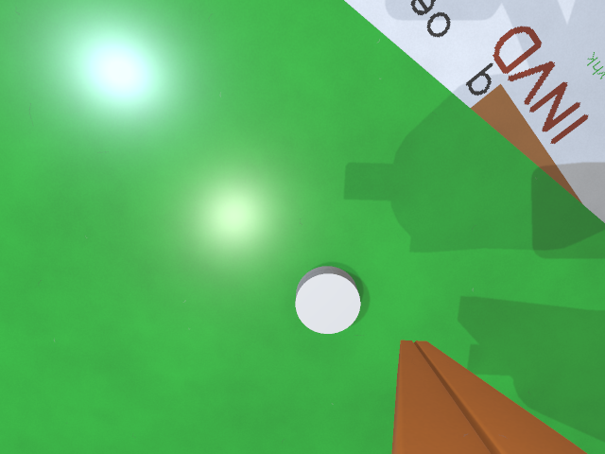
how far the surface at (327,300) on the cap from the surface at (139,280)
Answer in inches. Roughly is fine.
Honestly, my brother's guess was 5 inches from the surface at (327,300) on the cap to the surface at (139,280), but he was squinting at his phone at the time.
~4 inches
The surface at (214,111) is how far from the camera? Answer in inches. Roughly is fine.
~7 inches
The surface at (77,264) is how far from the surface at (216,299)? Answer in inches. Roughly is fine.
~3 inches
